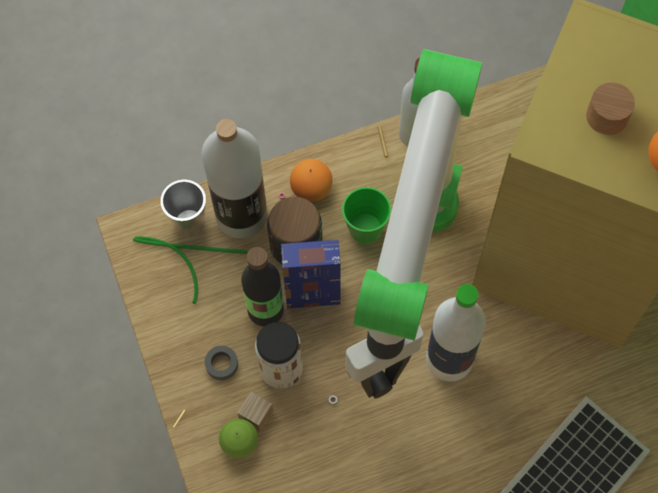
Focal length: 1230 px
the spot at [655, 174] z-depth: 1.58 metres
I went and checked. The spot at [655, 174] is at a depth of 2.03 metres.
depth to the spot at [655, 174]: 2.03 metres
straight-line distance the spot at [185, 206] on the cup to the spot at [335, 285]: 0.4 metres
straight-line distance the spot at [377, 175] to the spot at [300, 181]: 0.19 metres
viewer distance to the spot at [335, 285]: 2.5 metres
